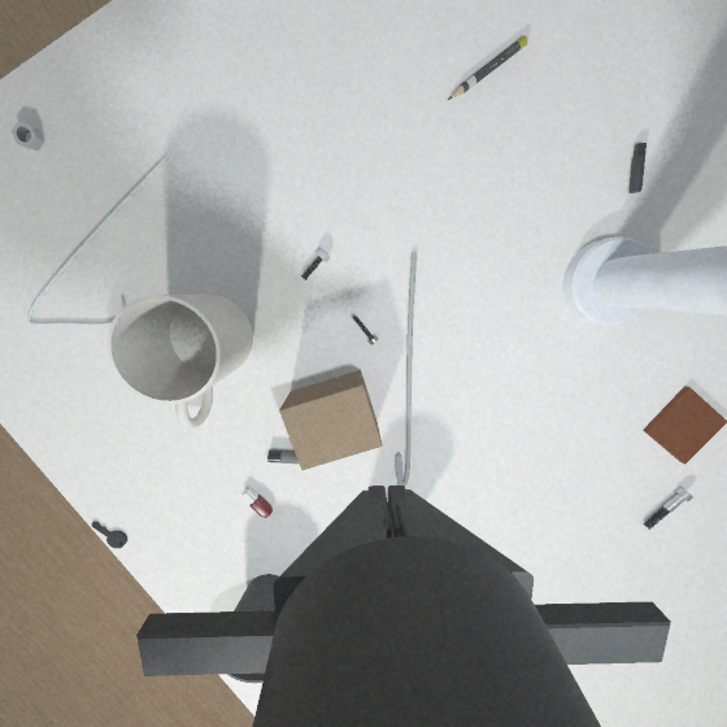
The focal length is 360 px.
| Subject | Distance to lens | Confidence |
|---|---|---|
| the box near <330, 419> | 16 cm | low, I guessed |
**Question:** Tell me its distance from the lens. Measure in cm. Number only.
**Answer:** 33.8

